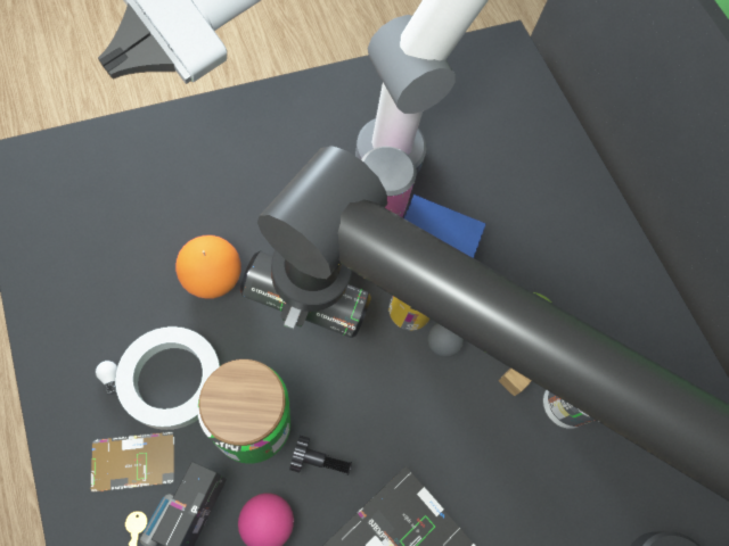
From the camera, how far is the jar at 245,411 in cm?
around 58 centimeters

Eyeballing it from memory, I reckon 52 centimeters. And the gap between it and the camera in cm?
around 58 centimeters

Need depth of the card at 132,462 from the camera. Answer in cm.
around 68 centimeters

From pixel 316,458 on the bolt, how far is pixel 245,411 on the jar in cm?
around 14 centimeters

